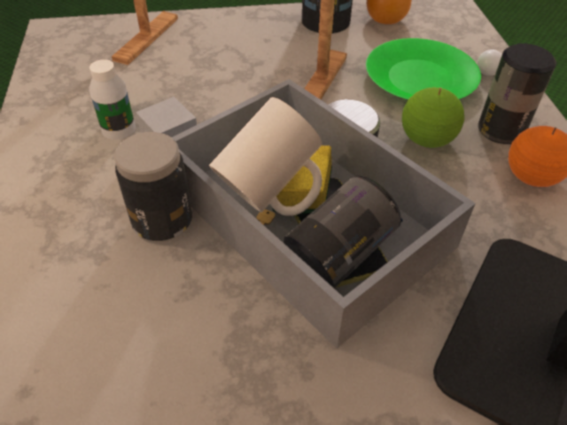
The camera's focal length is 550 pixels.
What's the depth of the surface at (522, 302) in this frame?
57.8cm
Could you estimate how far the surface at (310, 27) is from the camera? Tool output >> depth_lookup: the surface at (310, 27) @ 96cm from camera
96cm
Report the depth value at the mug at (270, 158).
56.7cm
